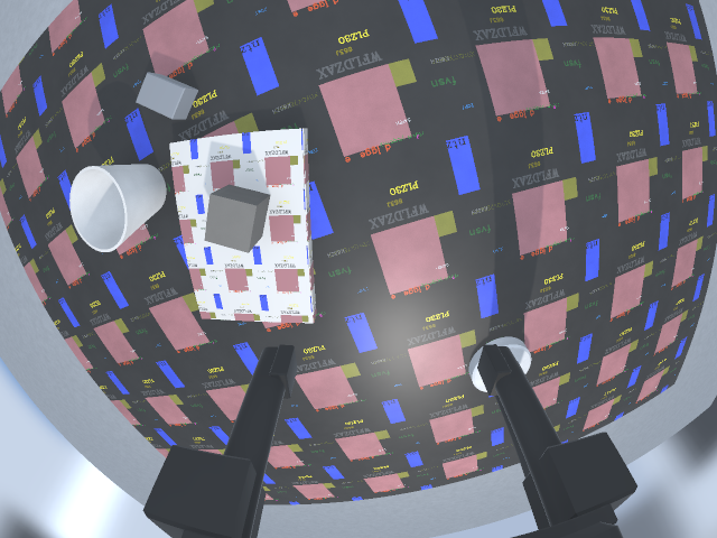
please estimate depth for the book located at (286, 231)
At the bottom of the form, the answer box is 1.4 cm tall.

30.3 cm.

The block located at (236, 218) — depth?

25.2 cm.

